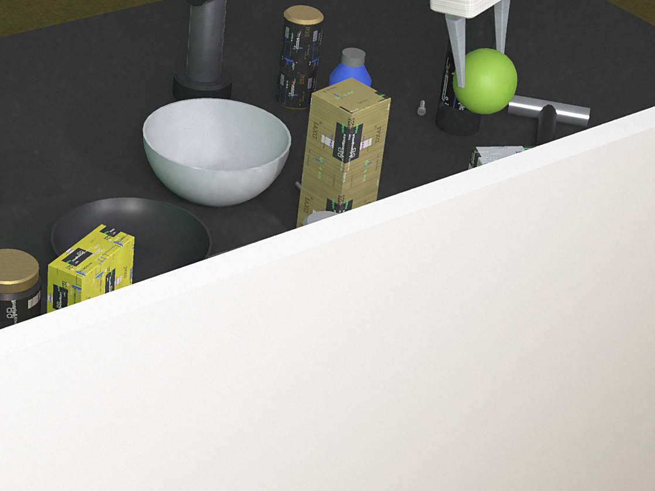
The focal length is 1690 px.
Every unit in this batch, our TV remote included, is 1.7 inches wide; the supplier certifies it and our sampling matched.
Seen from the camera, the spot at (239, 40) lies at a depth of 95.8 inches.
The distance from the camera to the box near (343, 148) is 74.8 inches.
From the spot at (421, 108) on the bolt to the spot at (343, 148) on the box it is 16.5 inches.
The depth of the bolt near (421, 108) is 90.4 inches.
